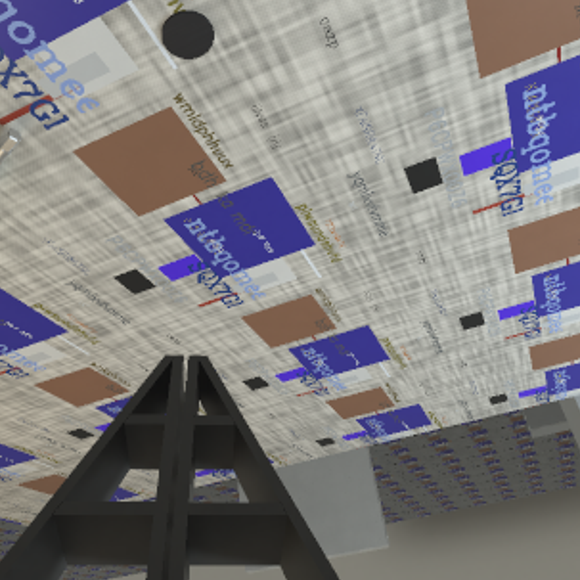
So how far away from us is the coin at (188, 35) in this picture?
259 mm
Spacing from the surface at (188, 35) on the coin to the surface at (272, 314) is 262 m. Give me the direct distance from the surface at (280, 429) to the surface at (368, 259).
332 mm
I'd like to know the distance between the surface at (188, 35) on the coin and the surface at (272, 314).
262 m can't be right. It looks like about 262 mm.
